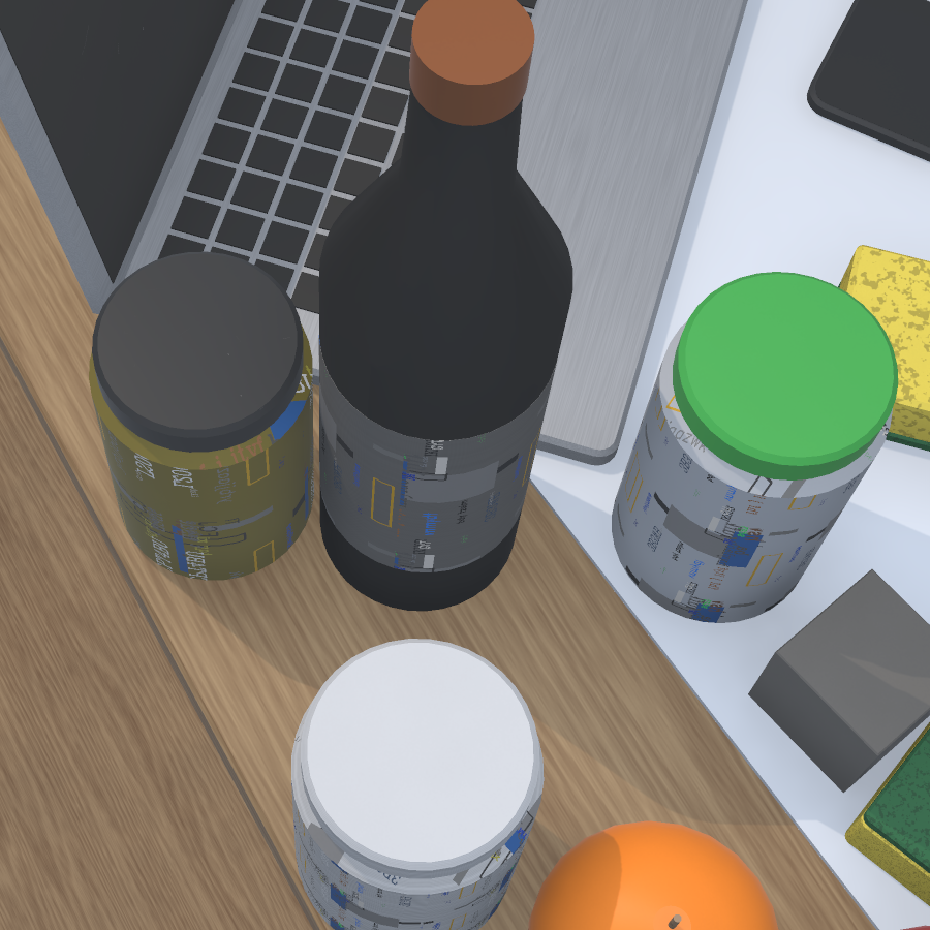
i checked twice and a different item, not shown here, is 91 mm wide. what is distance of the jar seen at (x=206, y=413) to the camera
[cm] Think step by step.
Physical span: about 7.3 cm
Opposite edges: (98, 417), (312, 415)
Apparent span = sqrt((312 - 98)^2 + (417 - 415)^2) = 214 px
Focal length: about 1920 px
Distance from the camera = focal length * physical span / apparent span = 1920 * 7.3 / 214 = 65.5 cm
